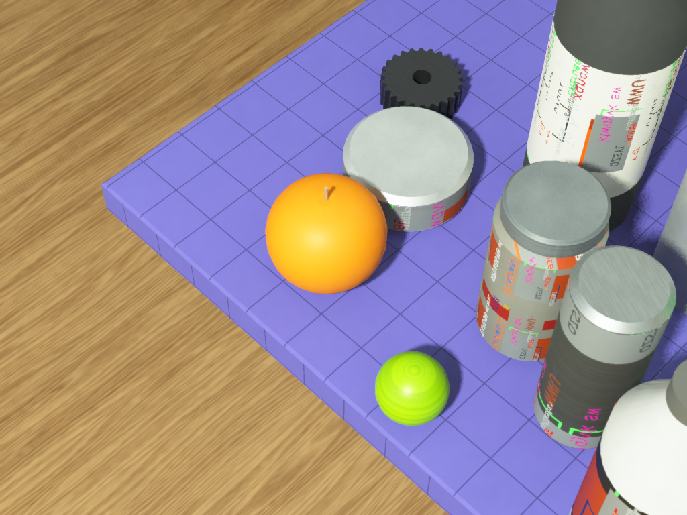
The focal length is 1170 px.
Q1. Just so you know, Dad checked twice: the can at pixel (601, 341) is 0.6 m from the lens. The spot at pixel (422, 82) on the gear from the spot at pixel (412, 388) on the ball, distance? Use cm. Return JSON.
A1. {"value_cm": 27.4}

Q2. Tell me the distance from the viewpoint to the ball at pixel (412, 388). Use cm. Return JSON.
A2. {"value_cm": 67.5}

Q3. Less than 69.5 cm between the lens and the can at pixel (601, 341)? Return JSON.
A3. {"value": true}

